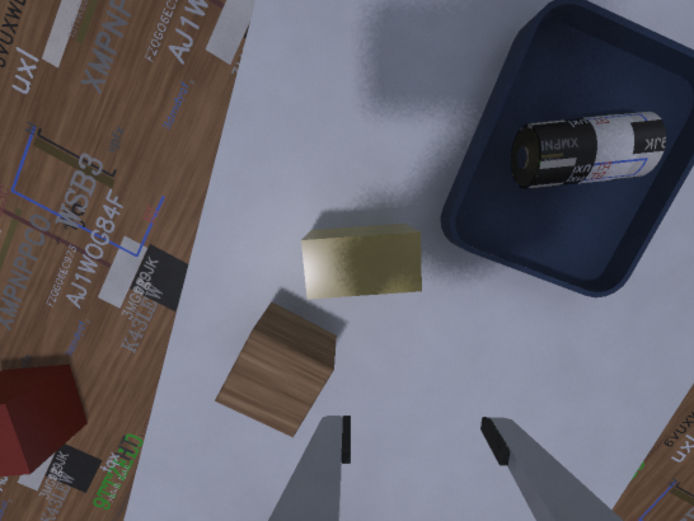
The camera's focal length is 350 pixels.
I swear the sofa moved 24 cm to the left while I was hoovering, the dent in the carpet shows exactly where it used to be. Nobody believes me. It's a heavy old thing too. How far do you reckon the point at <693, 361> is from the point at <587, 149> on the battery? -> 18 cm
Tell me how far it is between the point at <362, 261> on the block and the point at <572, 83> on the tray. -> 15.5 cm
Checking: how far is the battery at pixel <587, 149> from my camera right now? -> 17.2 cm
